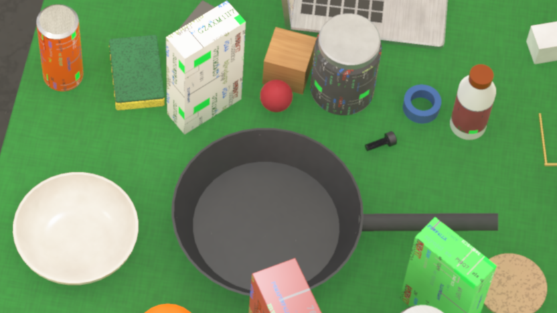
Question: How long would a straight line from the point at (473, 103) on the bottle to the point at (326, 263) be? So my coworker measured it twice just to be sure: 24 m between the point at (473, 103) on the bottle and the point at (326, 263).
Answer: About 0.28 m, going by the photo. Is 24 m a typo?

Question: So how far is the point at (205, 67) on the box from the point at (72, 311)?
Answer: 0.34 m

